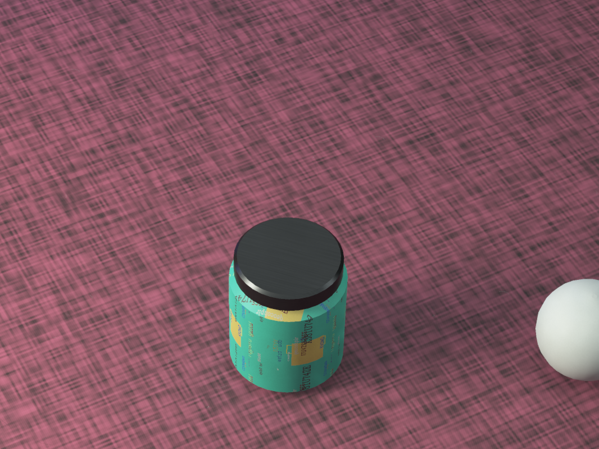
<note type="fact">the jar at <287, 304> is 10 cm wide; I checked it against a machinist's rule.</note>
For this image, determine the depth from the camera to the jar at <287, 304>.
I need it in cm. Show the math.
Physical size = 10.0 cm (your figure)
Opposite edges: (229, 304), (345, 304)
Size in pixels = 345 − 229 = 116 px
Focal length ≈ 1890 px
Distance from the camera = focal length × physical size ÷ size in pixels = 1890 × 10.0 ÷ 116 = 162.9 cm
